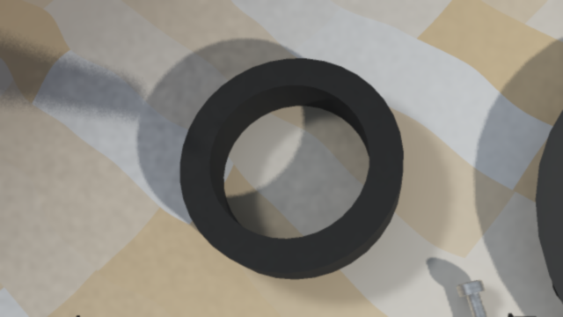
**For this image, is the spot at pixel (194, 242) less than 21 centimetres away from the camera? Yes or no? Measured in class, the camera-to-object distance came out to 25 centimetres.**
no

